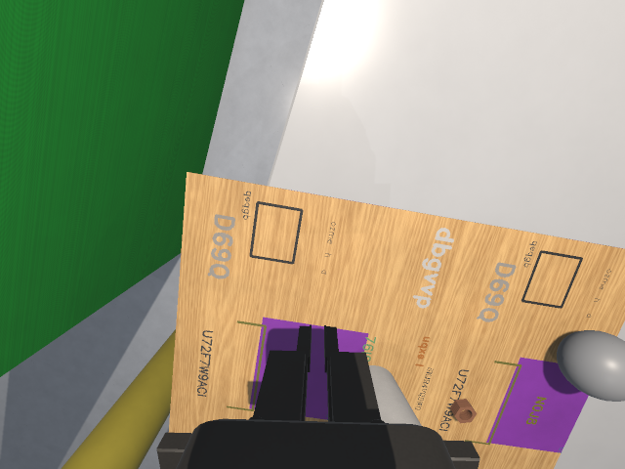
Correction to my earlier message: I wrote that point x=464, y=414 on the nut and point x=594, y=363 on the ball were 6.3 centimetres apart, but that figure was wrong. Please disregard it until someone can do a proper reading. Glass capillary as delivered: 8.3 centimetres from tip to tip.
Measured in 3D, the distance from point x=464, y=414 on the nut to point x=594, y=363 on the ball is 12.4 centimetres.
